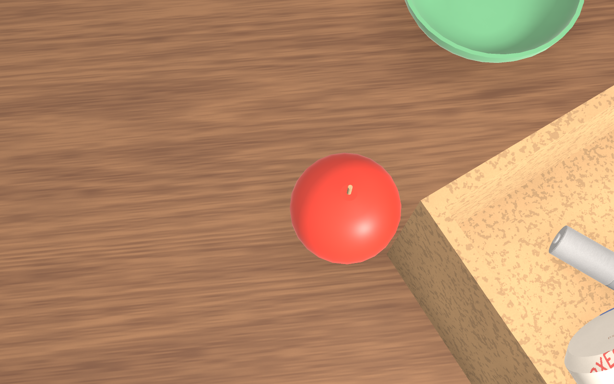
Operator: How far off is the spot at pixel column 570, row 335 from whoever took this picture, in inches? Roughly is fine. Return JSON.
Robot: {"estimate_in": 15}
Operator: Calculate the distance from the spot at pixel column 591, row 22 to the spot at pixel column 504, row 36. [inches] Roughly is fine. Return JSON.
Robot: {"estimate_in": 3}
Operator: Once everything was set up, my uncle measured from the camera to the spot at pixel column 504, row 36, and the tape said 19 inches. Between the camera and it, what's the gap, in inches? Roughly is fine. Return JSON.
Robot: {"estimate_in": 19}
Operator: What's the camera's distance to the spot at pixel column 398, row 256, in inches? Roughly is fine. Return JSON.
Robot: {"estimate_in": 16}
